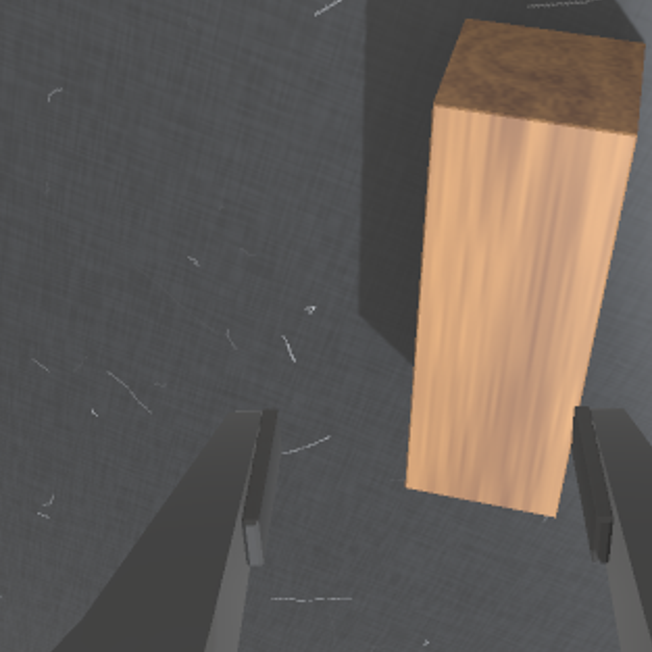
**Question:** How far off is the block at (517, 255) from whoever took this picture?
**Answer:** About 215 millimetres

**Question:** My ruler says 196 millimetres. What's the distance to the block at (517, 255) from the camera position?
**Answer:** 196 millimetres

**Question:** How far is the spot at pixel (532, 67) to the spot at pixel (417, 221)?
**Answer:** About 57 millimetres

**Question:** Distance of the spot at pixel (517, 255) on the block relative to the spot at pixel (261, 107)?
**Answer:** About 69 millimetres

